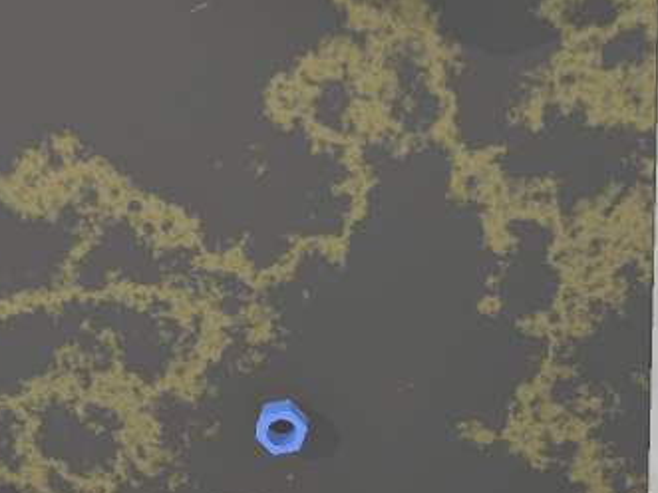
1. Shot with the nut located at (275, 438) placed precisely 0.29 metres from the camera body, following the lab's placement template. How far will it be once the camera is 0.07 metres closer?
0.22 metres
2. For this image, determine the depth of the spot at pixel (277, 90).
0.257 metres
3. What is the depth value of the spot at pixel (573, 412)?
0.302 metres
